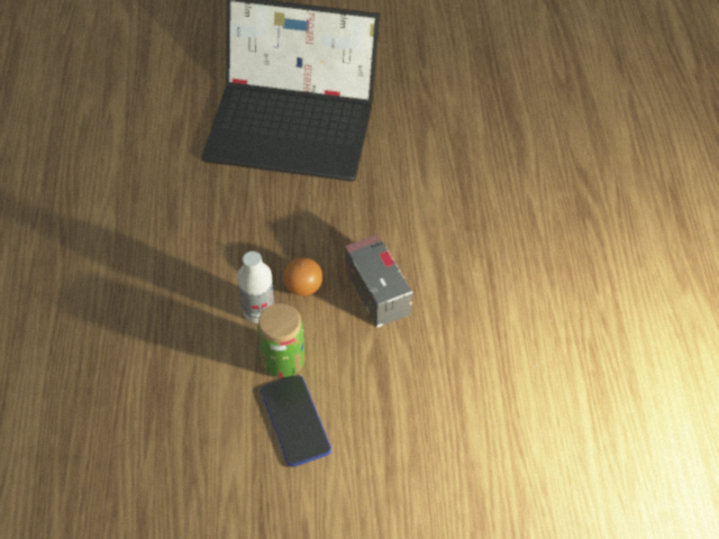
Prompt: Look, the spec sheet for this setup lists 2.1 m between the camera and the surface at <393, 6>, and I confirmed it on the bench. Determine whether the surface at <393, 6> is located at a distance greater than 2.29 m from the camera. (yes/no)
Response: No.

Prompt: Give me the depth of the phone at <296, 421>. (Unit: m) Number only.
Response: 1.57

